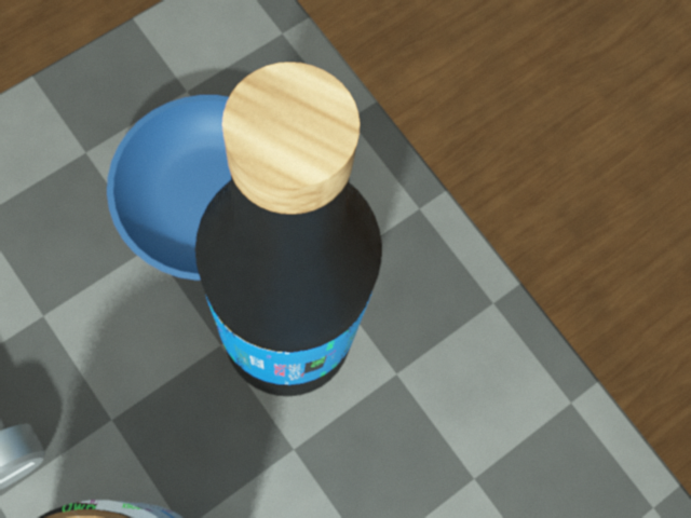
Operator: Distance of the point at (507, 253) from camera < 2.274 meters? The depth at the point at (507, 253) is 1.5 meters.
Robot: Yes
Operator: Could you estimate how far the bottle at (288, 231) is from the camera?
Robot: 0.246 meters
